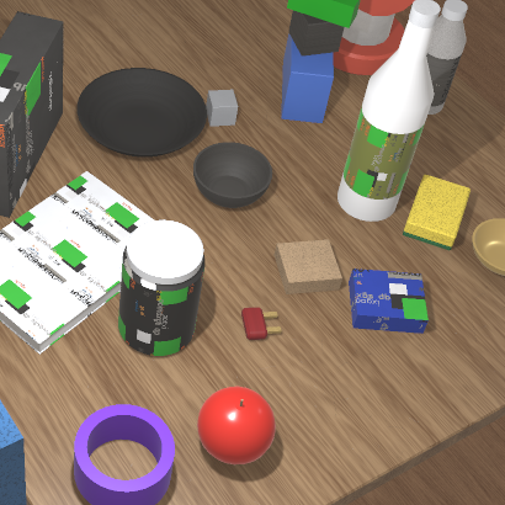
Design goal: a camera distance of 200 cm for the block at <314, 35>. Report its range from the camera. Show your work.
Real size ≈ 6.9 cm
Endpoints: (290, 30), (339, 47)
Size in pixels = √((339 - 290)² + (47 - 30)²) = 52 px
Focal length ≈ 1100 px
Distance = focal length × real size / size in pixels = 1100 × 6.9 / 52 = 146.0 cm
